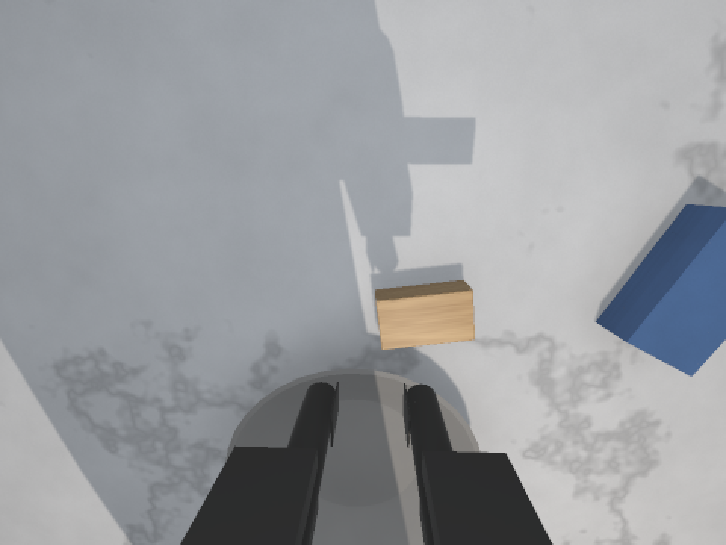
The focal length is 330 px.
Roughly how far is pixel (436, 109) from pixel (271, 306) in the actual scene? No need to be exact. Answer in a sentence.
Pixel (436, 109) and pixel (271, 306) are 5 inches apart.
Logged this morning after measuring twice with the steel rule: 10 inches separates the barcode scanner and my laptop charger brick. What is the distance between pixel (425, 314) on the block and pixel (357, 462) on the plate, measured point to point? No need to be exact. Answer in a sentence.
Measured in 3D, the distance from pixel (425, 314) on the block to pixel (357, 462) on the plate is 5 inches.
